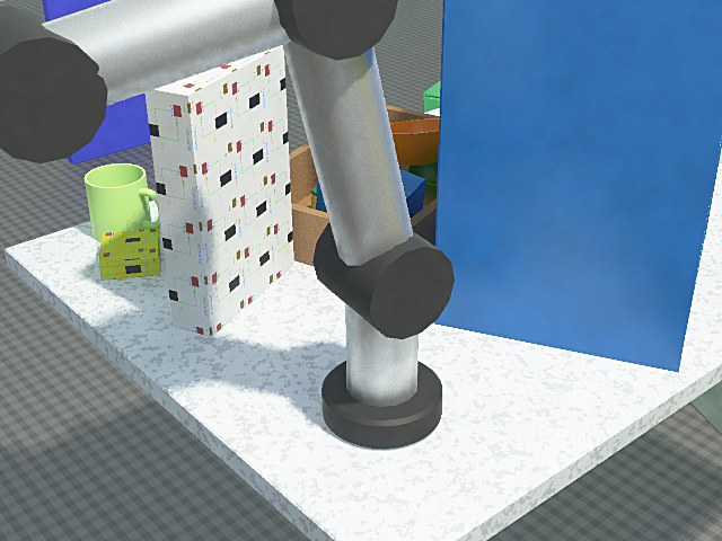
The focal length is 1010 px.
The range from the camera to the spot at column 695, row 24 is 0.906 m.
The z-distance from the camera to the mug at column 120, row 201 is 1.312 m.
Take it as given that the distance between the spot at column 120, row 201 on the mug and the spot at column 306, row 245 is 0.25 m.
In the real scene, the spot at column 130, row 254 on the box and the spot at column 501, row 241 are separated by 0.47 m, point to point.
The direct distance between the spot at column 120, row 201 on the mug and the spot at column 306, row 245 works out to 0.25 m.
